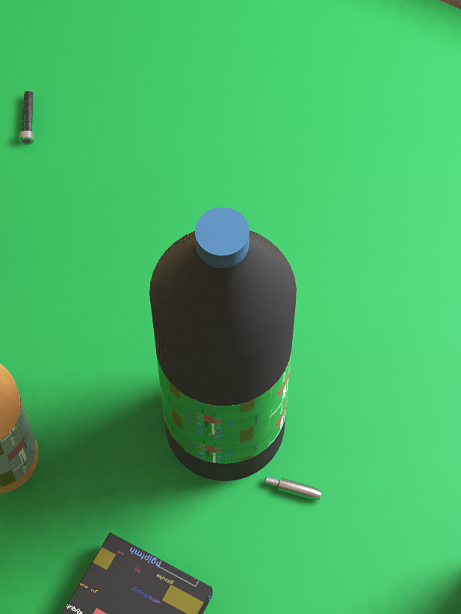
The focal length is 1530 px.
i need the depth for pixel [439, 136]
About 1227 millimeters
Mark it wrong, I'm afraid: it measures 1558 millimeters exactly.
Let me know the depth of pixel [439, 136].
1558 millimeters
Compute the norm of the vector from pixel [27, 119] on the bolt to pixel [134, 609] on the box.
About 521 millimeters
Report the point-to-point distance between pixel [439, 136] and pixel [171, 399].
About 460 millimeters
